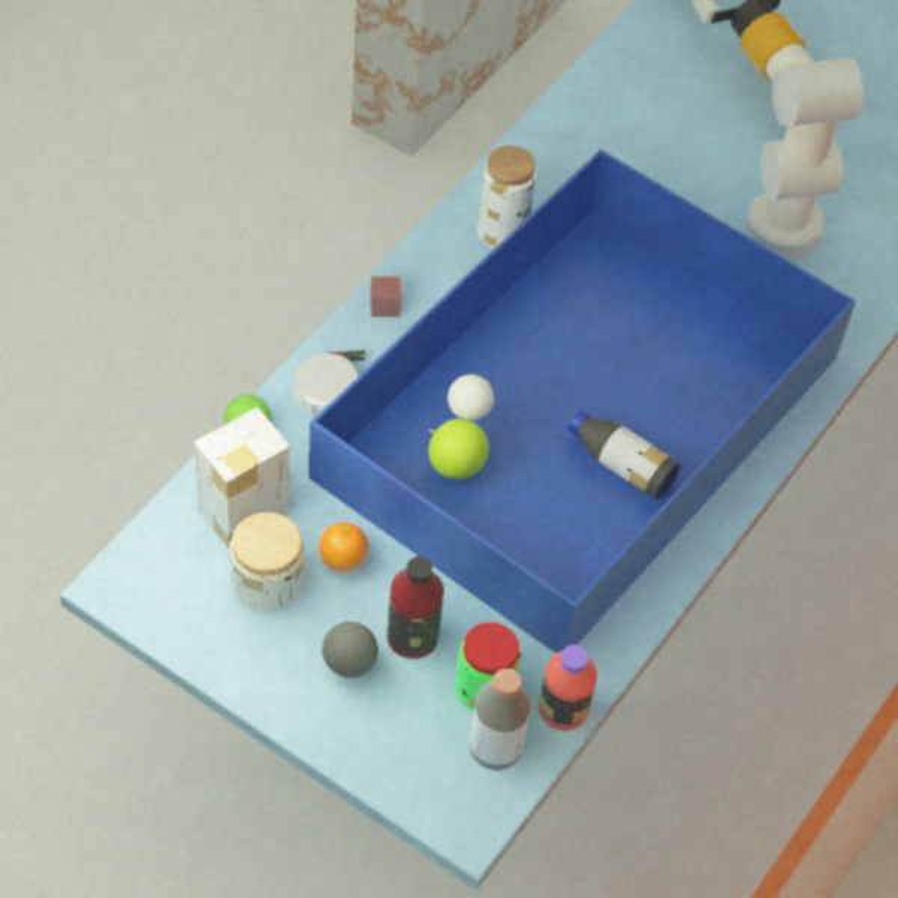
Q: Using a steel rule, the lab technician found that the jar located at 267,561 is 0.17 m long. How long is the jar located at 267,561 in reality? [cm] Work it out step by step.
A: Actual size = 17.0 cm (your figure)
So the length is 17.0 cm.
